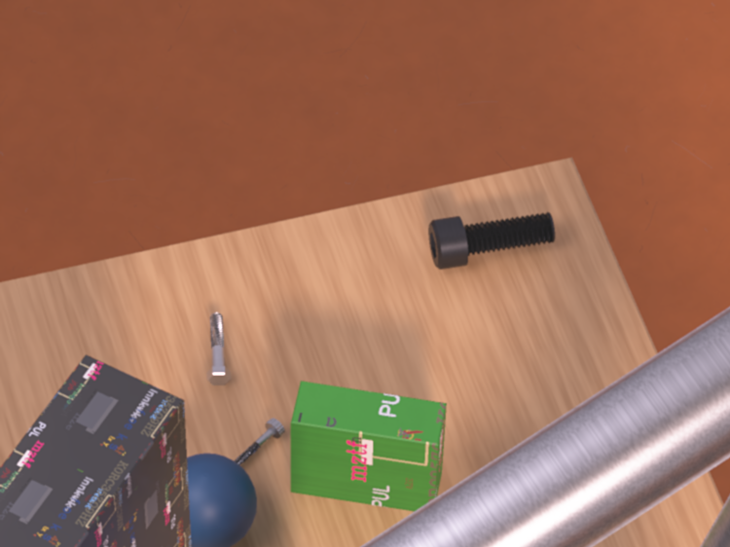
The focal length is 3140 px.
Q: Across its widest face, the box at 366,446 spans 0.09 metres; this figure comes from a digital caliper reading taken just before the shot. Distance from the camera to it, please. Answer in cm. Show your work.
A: True span = 9.0 cm (your figure)
Edge pixels: (291, 435), (442, 459)
Span in pixels = sqrt((442 - 291)**2 + (459 - 435)**2) = 153 px
Distance = focal length * true span / span in pixels = 3140 * 9.0 / 153 = 184.7 cm
